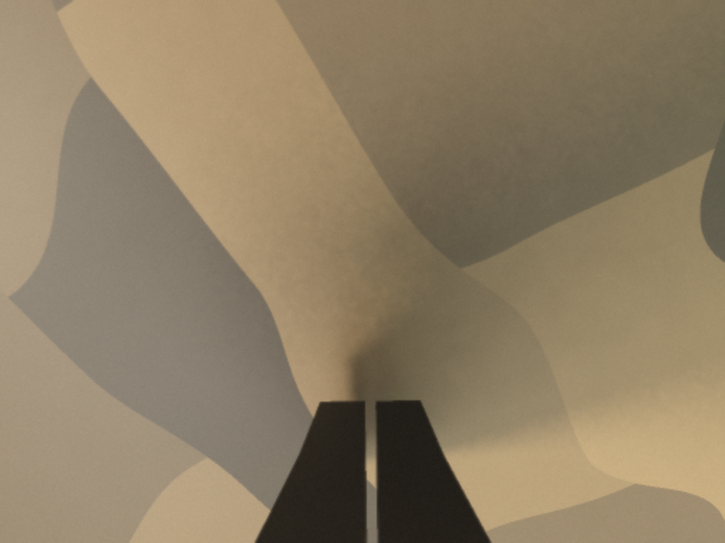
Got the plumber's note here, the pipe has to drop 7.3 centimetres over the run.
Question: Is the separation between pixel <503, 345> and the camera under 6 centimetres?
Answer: No.

